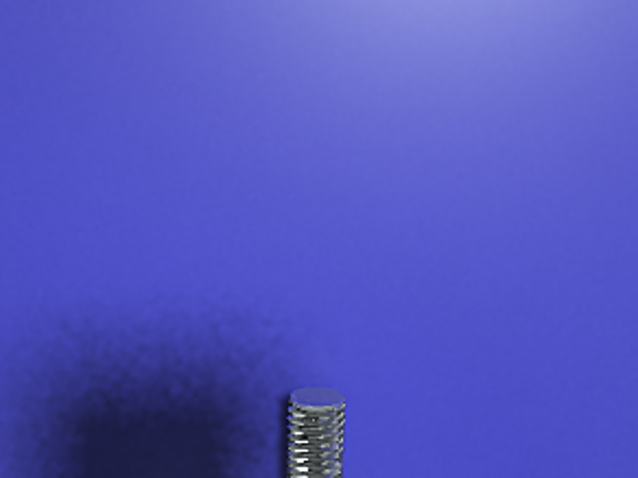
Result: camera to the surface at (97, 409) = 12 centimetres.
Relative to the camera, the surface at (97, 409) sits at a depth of 12 centimetres.
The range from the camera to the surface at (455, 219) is 11.6 centimetres.
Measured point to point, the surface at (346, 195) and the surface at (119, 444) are 5.7 centimetres apart.
